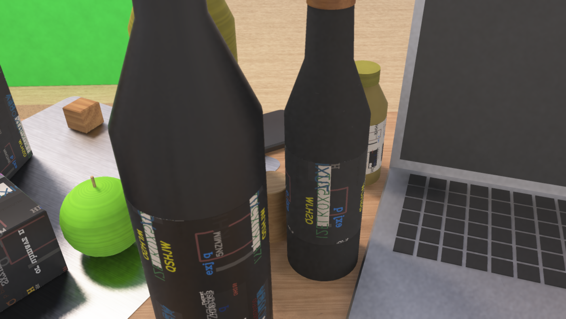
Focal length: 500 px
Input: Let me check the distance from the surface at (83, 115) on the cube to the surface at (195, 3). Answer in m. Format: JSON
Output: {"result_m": 0.423}
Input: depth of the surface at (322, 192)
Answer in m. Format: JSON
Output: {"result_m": 0.35}
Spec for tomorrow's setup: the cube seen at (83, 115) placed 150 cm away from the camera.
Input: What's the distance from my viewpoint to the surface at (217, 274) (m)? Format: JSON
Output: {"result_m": 0.262}
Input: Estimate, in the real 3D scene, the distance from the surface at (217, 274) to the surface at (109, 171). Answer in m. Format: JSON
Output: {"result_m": 0.312}
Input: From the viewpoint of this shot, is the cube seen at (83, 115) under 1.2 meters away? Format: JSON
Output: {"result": true}
